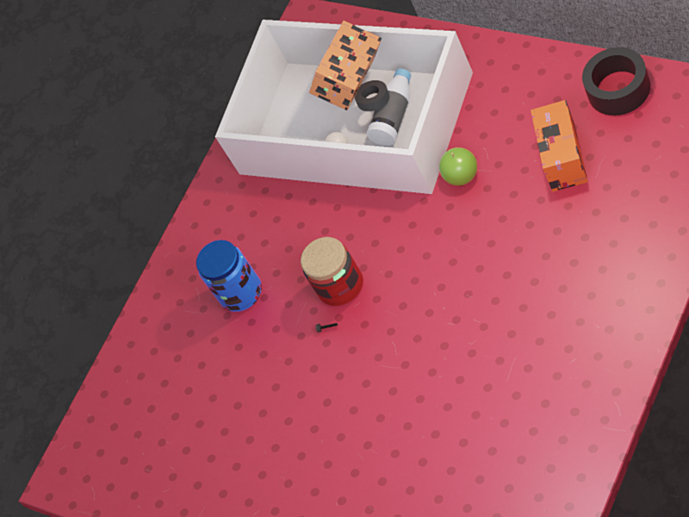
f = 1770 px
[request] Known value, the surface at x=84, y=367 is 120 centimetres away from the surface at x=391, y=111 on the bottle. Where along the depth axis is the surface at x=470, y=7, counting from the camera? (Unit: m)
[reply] That's 3.83 m.
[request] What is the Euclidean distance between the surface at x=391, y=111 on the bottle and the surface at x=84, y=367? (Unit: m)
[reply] I'll go with the given 1.2 m.
